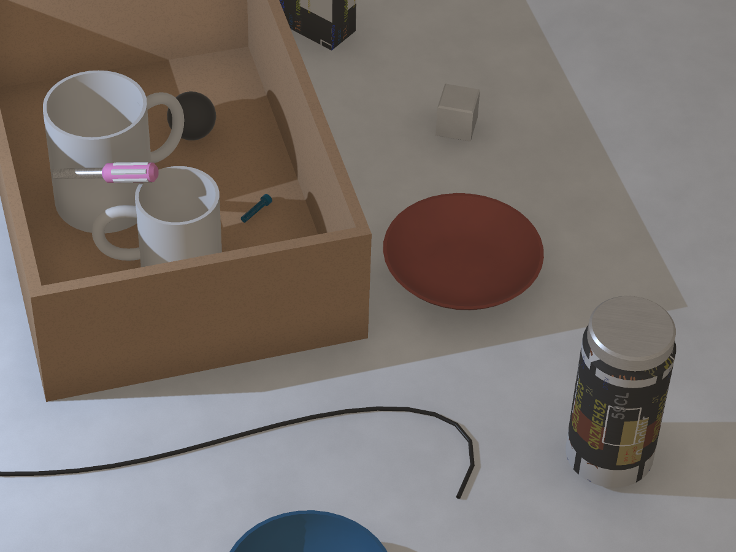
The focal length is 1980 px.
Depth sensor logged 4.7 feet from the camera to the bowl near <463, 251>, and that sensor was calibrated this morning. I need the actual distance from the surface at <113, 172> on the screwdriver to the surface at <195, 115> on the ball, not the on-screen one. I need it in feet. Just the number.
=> 0.4
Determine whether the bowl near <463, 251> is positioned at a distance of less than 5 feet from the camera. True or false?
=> True
